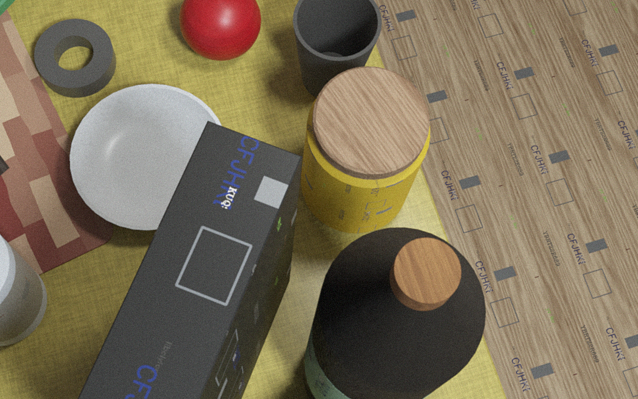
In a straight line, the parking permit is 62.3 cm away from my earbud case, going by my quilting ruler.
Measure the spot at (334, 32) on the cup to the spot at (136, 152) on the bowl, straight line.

18.8 cm

